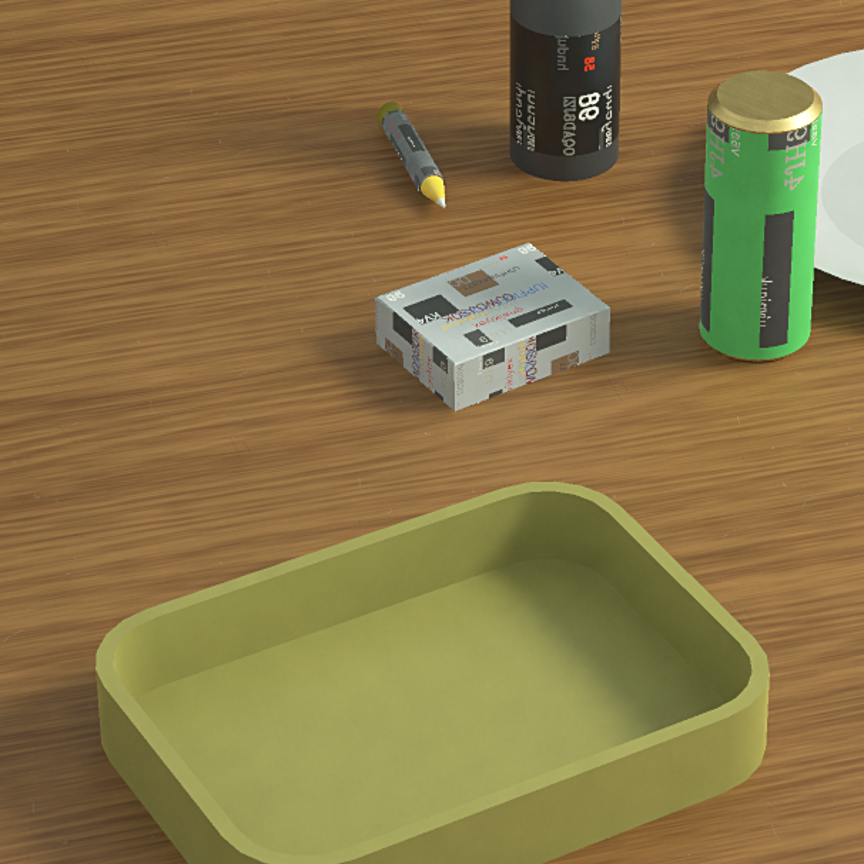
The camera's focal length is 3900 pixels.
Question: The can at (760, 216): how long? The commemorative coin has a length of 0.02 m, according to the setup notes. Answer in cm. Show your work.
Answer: Depth ≈ 182.4 cm
Opposite edges: (754, 363), (766, 72)
Apparent size = sqrt((766 - 754)^2 + (363 - 72)^2) = 291 px
Real size = depth * apparent size / focal length = 182.4 * 291 / 3900 = 13.6 cm
